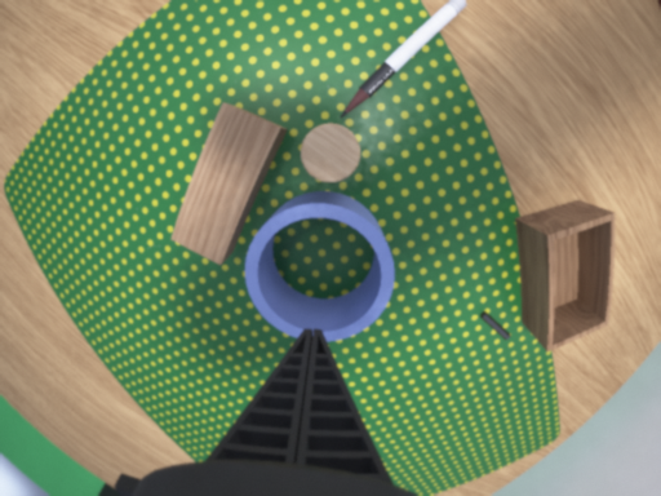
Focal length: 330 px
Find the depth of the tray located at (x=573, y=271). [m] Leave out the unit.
0.242
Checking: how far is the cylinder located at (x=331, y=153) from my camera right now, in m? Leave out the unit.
0.174
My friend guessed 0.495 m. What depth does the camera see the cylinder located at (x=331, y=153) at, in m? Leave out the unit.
0.174
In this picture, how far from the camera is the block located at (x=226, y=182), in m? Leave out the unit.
0.205
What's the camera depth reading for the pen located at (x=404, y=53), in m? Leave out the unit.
0.191
